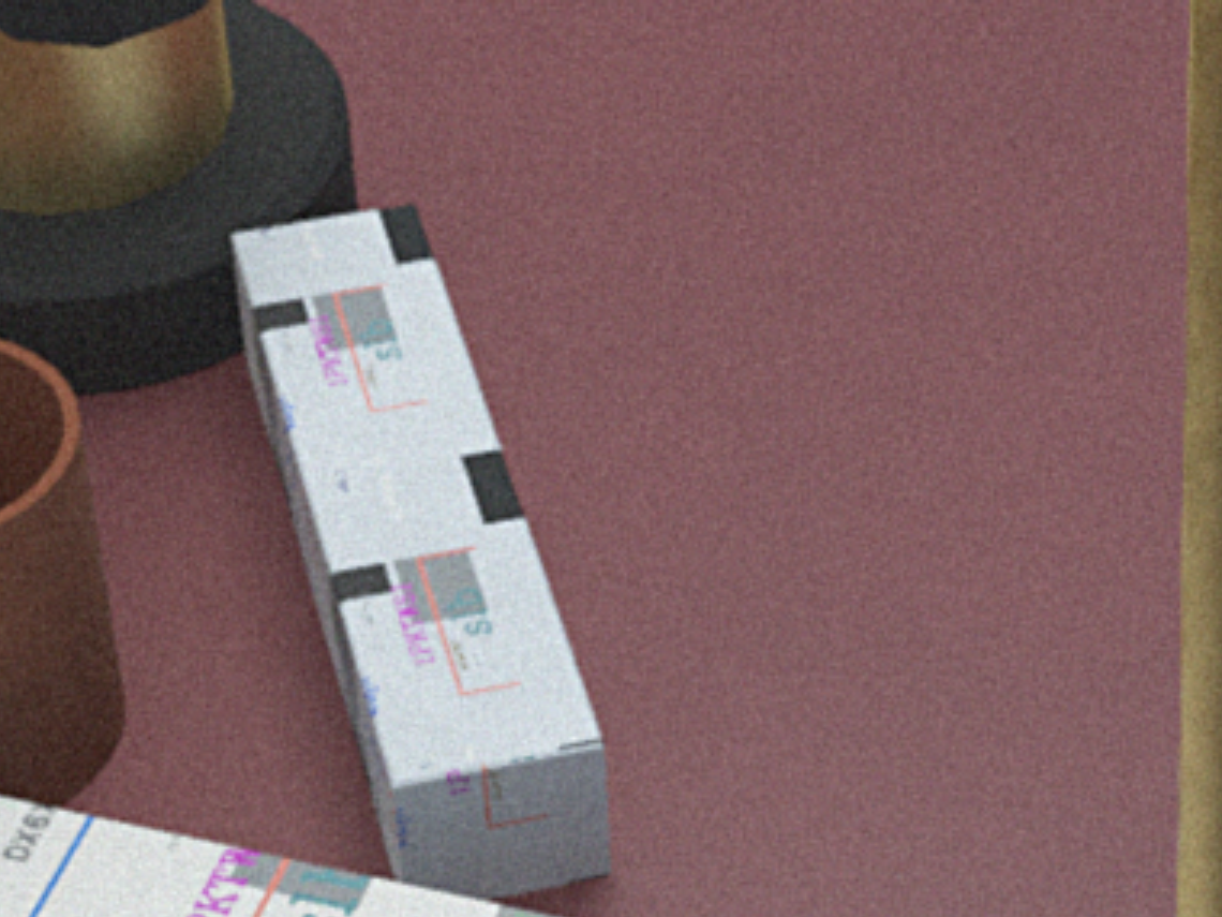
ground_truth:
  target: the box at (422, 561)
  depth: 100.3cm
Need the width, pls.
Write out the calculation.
Depth = 100.3 cm (from the question)
Edges: (314, 586), (525, 525)
Size in the image = √((525 - 314)² + (586 - 525)²) = 220 px
Focal length ≈ 4100 px
True size = depth · size in the image / focal length = 100.3 · 220 / 4100 = 5.4 cm
